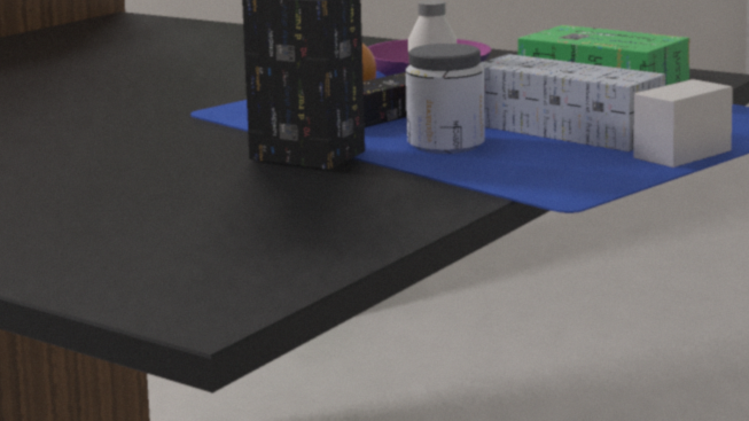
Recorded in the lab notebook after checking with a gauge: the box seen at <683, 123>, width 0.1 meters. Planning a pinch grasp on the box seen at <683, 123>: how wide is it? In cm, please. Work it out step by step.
Actual span = 10.0 cm (from the question)
So the width is 10.0 cm.
